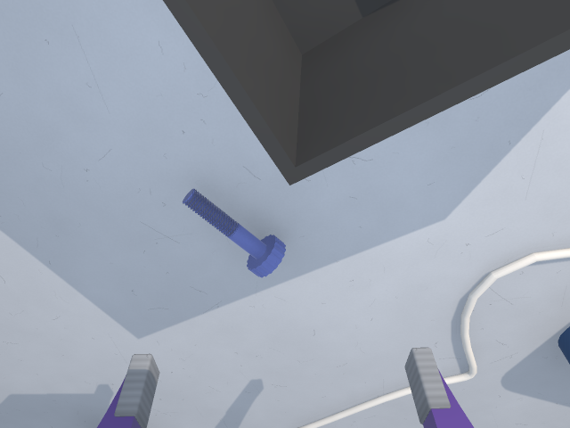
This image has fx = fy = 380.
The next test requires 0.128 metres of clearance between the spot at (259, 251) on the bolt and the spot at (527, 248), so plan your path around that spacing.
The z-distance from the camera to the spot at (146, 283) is 0.204 metres.
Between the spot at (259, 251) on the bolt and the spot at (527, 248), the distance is 0.123 metres.
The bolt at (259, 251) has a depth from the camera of 0.169 metres.
